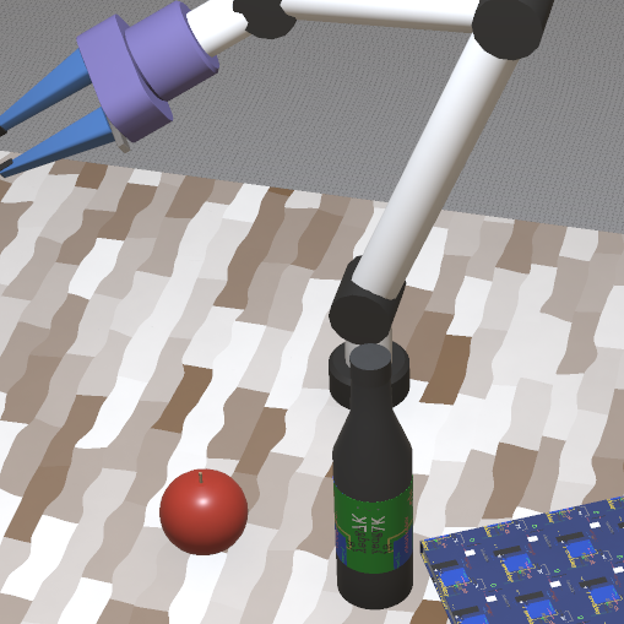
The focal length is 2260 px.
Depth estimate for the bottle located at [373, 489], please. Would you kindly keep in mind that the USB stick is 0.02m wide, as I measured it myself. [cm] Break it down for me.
True size ≈ 5.8 cm
Edges: (334, 476), (412, 476)
Size in the image = 412 - 334 = 78 px
Depth = focal length · true size / size in the image = 2260 · 5.8 / 78 = 168.1 cm
